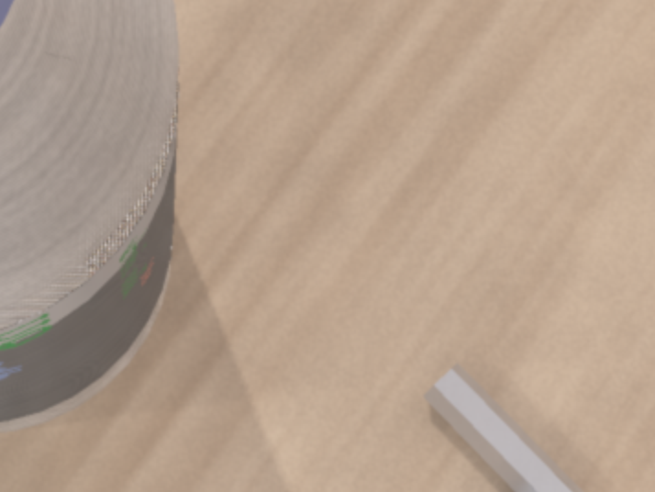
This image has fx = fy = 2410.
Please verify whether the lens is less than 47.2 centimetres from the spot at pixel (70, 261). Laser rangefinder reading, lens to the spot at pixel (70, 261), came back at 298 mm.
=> Yes
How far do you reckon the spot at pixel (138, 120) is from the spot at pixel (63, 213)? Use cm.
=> Approximately 1.5 centimetres
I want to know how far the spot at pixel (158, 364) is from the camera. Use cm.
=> Approximately 43.1 centimetres
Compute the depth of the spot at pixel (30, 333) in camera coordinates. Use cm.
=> Approximately 32.8 centimetres
